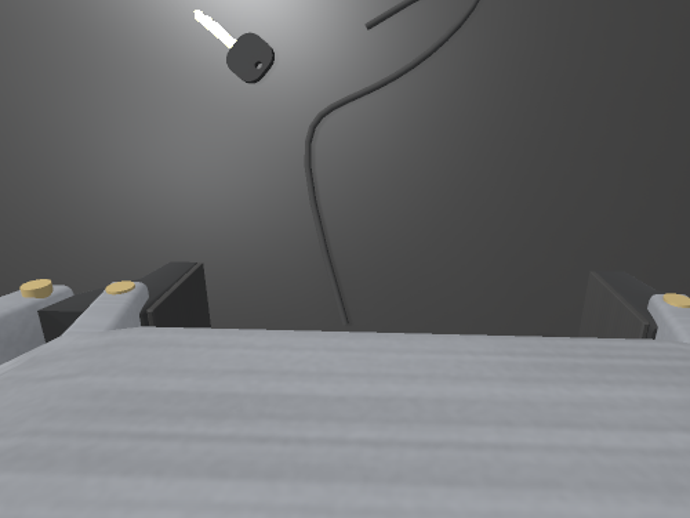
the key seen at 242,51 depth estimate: 0.24 metres
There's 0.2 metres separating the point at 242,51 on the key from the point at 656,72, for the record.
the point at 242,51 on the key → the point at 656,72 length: 0.2 metres
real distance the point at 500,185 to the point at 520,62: 0.06 metres
